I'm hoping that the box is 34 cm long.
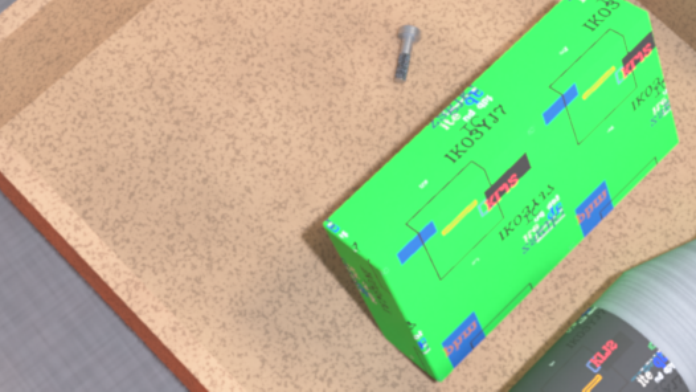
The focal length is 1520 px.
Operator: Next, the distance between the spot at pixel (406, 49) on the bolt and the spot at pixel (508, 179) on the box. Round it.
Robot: I get 12 cm.
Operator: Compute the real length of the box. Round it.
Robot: Roughly 17 cm at its longest.
